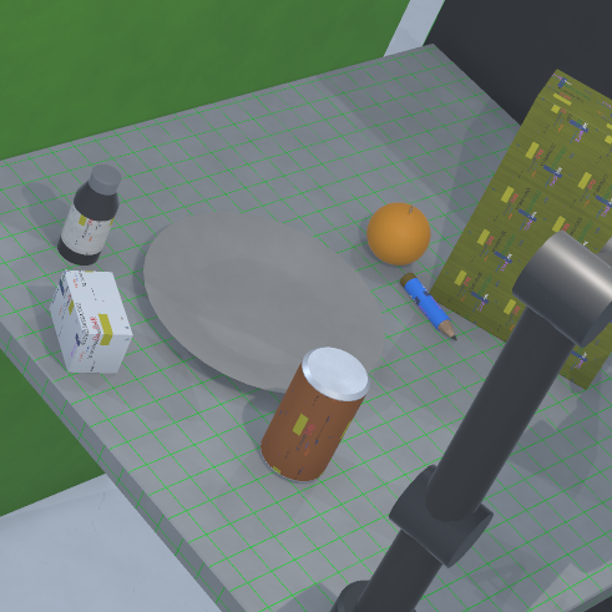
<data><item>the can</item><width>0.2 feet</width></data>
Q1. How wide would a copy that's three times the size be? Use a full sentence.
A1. That would be 0.6 feet.

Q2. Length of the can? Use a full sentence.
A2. The true length of the can, not its pixel size, is 0.4 feet.

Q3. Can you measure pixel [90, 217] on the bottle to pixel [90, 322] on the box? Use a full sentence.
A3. The Euclidean distance from pixel [90, 217] on the bottle to pixel [90, 322] on the box measures 0.4 feet.

